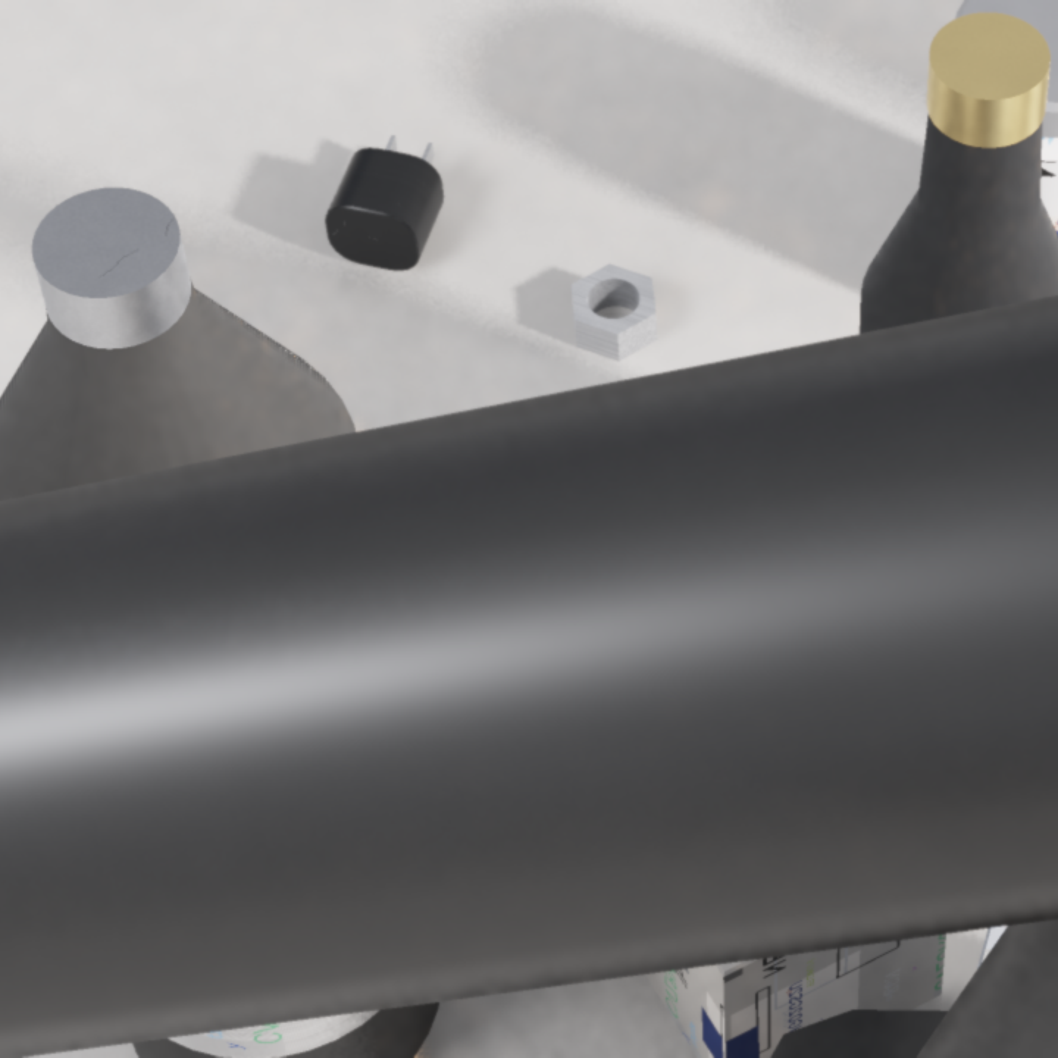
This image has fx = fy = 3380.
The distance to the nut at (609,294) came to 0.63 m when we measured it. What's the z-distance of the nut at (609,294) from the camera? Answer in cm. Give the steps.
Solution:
Distance ≈ 63.0 cm, as given
There's nothing to calculate: the depth is 63.0 cm.
